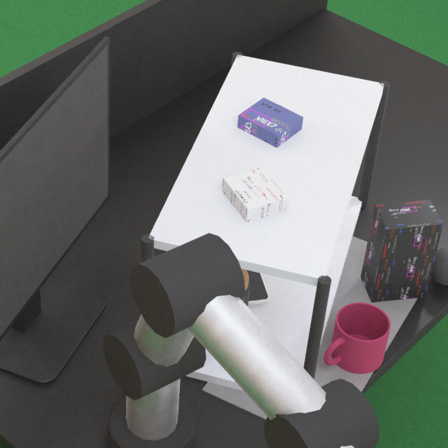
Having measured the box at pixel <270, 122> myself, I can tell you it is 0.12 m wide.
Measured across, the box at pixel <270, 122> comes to 0.12 m.
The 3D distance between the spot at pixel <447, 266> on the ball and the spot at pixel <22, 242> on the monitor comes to 1 m.
